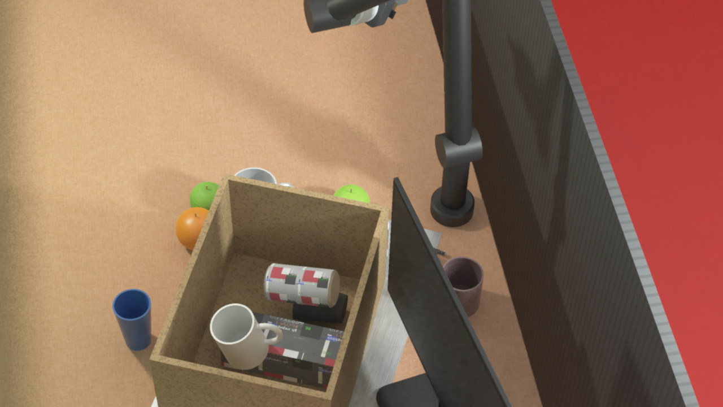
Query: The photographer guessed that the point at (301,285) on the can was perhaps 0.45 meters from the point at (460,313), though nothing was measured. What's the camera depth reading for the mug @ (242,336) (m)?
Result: I'd say 2.47m.
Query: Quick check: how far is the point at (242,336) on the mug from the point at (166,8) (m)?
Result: 0.93m or so.
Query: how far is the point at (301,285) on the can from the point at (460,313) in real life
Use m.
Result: Straight line: 0.42m.
